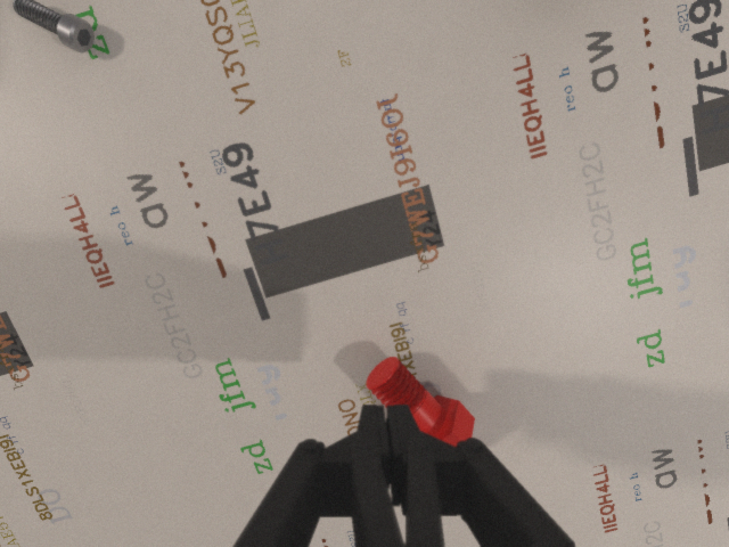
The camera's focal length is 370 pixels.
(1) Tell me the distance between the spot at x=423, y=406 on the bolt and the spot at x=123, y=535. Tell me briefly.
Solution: Somewhere around 183 mm.
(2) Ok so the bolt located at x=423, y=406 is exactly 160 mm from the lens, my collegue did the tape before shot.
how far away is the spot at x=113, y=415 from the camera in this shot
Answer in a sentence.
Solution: It's 184 mm away.
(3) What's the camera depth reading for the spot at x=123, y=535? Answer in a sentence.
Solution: The camera is 197 mm from the spot at x=123, y=535.
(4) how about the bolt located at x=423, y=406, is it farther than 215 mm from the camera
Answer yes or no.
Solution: no
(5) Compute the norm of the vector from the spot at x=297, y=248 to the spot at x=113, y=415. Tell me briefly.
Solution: 126 mm
